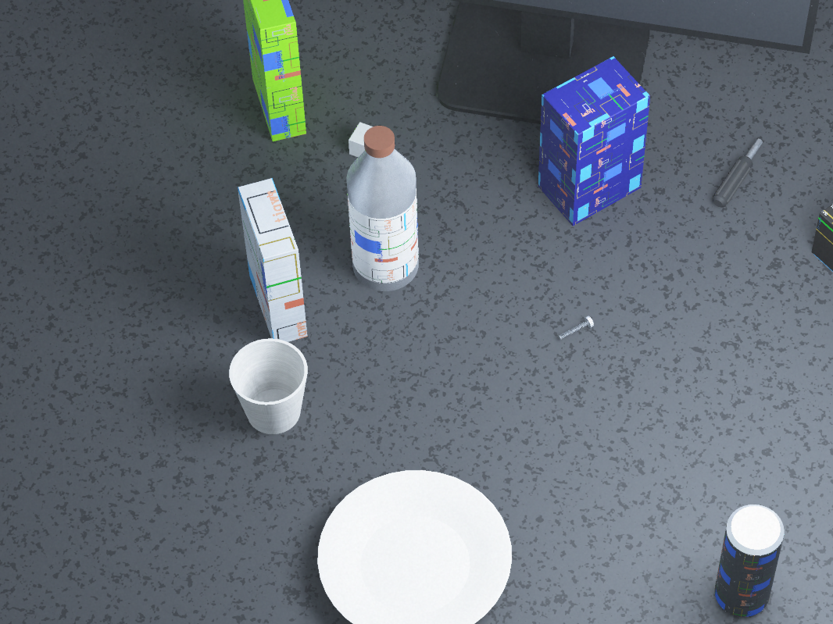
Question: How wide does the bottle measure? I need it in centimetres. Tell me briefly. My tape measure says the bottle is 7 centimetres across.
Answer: 7 centimeters

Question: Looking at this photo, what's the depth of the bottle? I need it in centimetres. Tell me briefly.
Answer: 241 centimeters from the camera.

